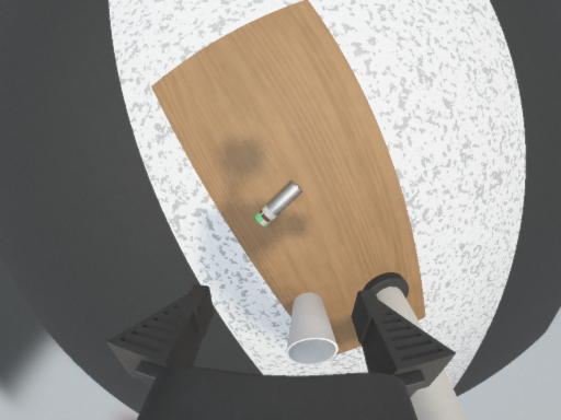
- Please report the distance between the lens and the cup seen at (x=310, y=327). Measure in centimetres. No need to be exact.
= 28
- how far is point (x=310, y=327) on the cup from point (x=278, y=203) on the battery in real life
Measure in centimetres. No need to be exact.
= 18
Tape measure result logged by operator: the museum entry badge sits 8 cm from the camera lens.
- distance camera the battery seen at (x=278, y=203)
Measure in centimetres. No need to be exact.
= 29
